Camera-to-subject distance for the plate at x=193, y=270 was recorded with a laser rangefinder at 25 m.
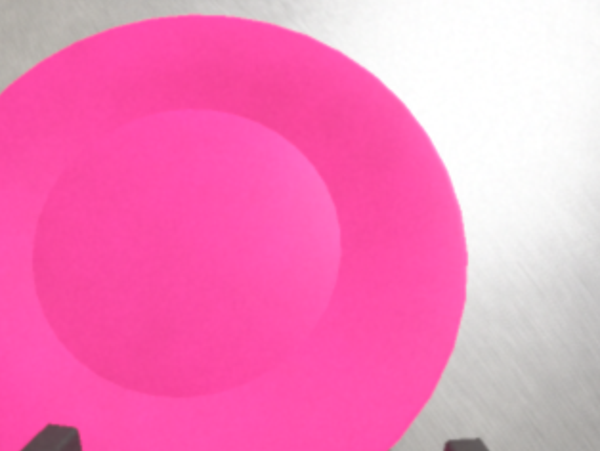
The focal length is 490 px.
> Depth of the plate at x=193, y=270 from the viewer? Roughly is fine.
About 0.2 m, going by the photo. Is 25 m a typo?
